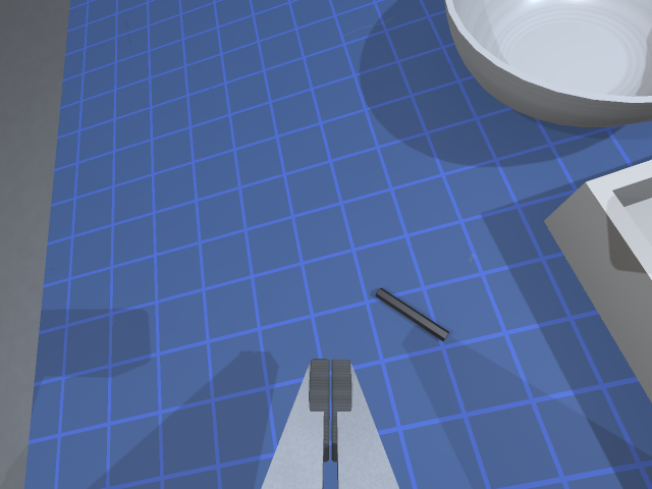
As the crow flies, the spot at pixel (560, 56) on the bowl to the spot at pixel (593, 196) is 12 cm.
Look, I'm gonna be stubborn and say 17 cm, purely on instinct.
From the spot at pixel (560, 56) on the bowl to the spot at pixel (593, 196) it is 12 cm.
